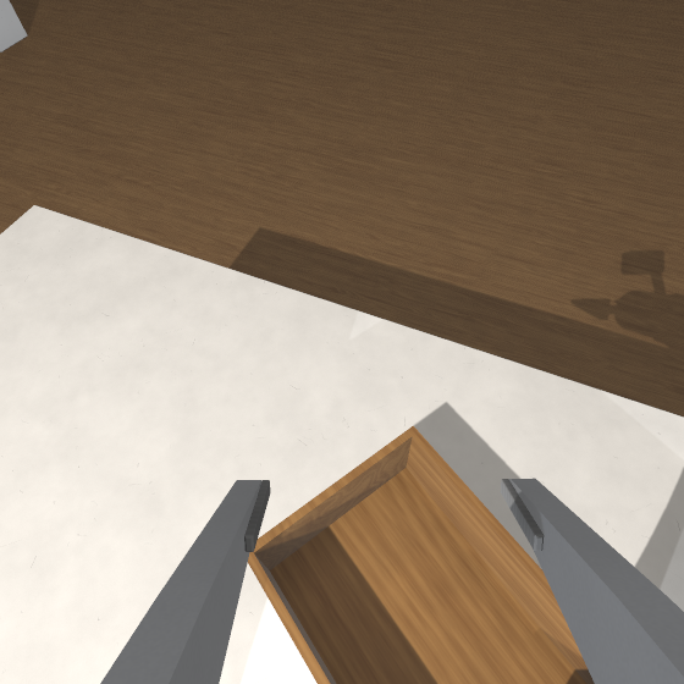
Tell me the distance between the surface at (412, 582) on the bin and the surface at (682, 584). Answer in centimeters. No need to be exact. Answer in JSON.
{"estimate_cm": 23}
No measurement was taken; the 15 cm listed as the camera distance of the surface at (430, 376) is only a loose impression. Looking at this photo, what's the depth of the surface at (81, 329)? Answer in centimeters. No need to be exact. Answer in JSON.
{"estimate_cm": 61}
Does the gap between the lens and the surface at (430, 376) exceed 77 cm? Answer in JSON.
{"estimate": false}
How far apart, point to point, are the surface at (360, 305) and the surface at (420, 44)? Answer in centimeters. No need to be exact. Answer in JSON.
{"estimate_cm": 162}
